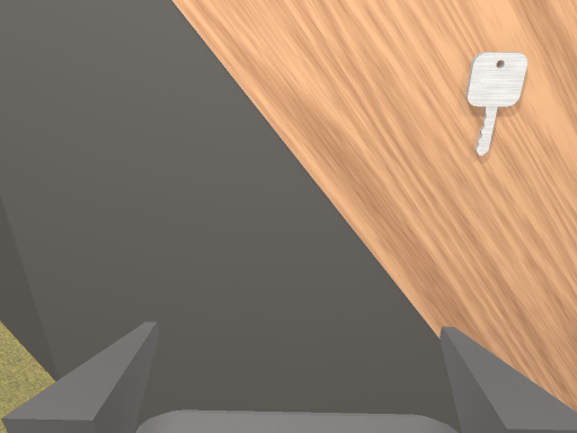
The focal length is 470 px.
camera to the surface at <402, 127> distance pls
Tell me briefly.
Its depth is about 257 millimeters.
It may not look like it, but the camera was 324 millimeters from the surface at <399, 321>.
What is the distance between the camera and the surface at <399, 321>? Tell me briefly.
You said it's 324 millimeters.
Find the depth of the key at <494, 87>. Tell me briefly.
242 millimeters from the camera.
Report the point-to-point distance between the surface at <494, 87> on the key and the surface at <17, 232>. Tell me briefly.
Straight line: 297 millimeters.
